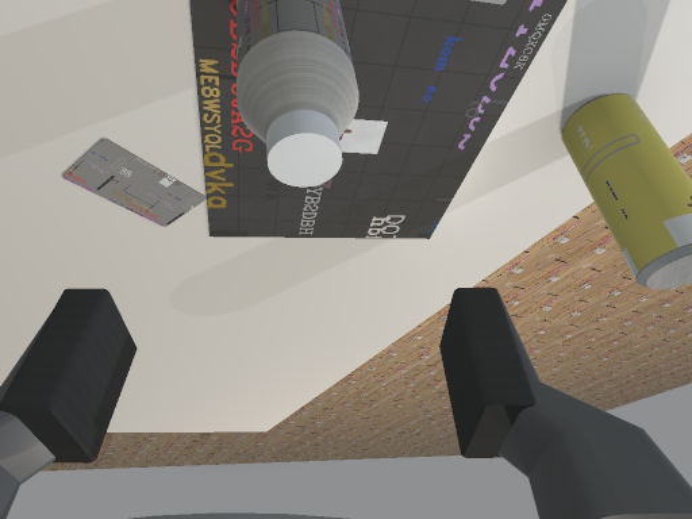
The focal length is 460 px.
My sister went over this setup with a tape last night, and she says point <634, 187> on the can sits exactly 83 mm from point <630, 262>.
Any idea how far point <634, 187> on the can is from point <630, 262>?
83 mm
